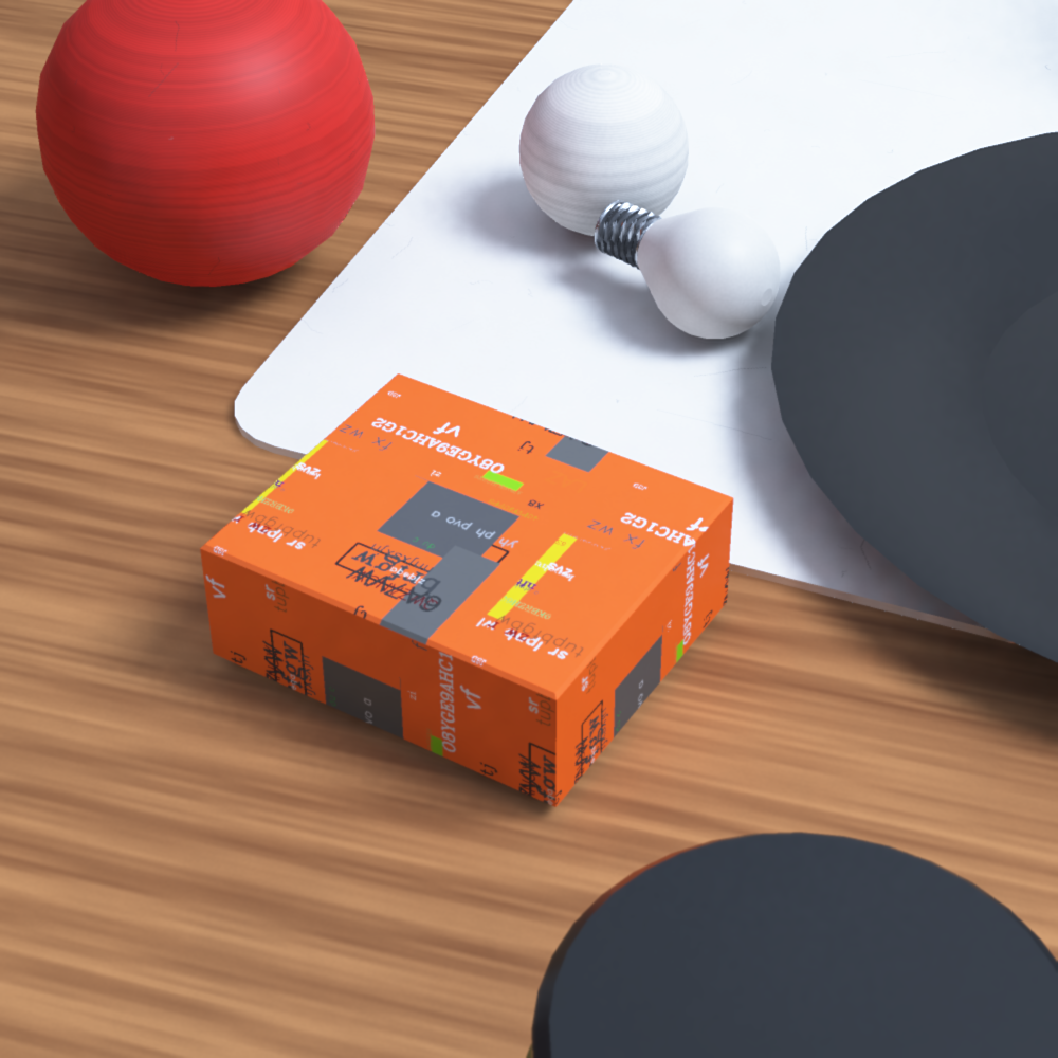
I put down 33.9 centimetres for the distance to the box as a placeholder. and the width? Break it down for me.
Distance ≈ 45.9 cm
Opposite edges: (272, 485), (673, 665)
Size in pixels = √((673 − 272)² + (665 − 485)²) = 440 px
Focal length ≈ 2290 px
Real size = distance × size in pixels / focal length = 45.9 × 440 / 2290 = 8.8 cm
